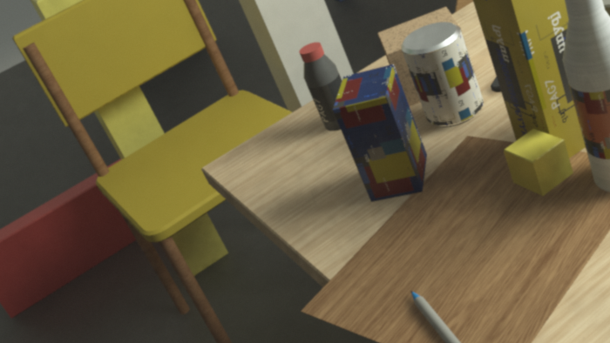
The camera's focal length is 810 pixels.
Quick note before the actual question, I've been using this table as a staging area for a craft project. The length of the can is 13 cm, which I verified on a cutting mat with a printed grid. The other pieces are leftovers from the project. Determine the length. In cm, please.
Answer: 13 cm
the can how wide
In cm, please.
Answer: 8 cm
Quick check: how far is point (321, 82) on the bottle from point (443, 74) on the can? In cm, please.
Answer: 18 cm
